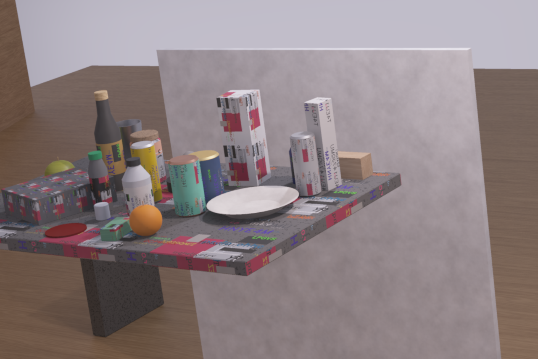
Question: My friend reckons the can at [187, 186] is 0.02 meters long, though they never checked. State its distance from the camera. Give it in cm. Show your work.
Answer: Actual size ≈ 13.2 cm
Endpoints: (182, 155), (192, 216)
Size in the image = sqrt((192 - 182)^2 + (216 - 155)^2) = 62 px
Focal length ≈ 1500 px
Distance = focal length * actual size / size in the image = 1500 * 13.2 / 62 = 319.4 cm
